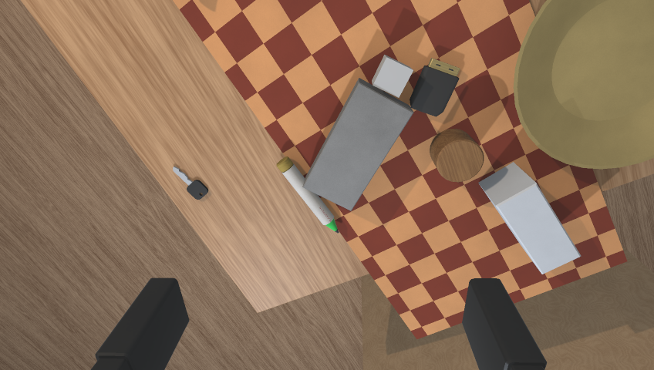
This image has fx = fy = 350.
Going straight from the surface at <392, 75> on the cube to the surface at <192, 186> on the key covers 23.5 cm.
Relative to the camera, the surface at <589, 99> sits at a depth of 30.9 cm.
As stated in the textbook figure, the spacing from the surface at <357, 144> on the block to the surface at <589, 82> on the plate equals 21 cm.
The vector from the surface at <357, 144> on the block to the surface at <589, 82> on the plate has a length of 21 cm.
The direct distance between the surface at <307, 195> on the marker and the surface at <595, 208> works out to 29.8 cm.
